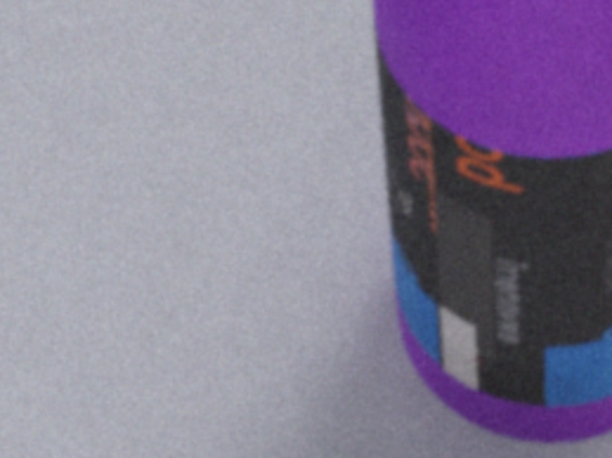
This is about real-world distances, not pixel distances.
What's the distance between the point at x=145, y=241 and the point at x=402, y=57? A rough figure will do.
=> About 13 cm apart.
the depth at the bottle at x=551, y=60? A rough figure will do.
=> The camera is 55 cm from the bottle at x=551, y=60.
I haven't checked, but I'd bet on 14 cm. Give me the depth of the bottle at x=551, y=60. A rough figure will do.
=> It's 55 cm away.
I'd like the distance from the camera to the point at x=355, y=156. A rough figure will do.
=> I'd say 69 cm.
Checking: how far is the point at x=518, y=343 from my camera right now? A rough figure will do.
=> 63 cm from the camera.
